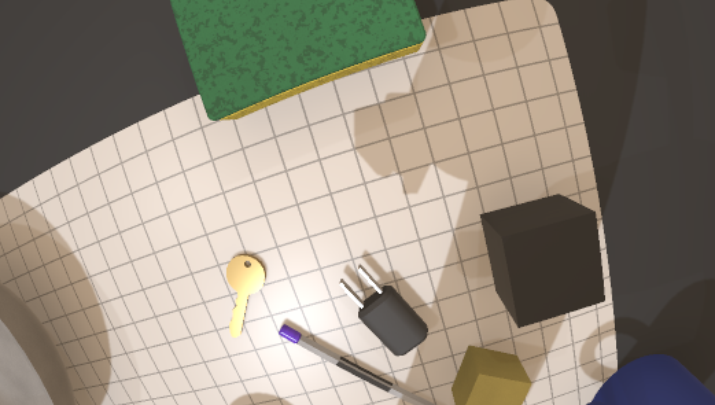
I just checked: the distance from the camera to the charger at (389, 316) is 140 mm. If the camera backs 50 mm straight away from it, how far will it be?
190 mm
